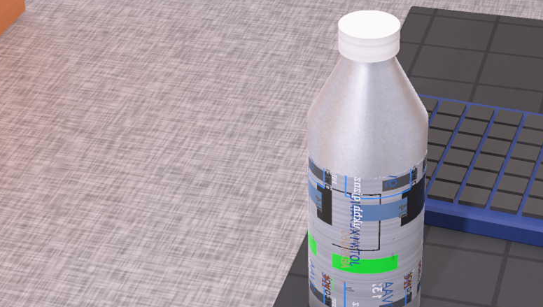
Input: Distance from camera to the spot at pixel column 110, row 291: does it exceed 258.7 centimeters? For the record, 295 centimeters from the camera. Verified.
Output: yes
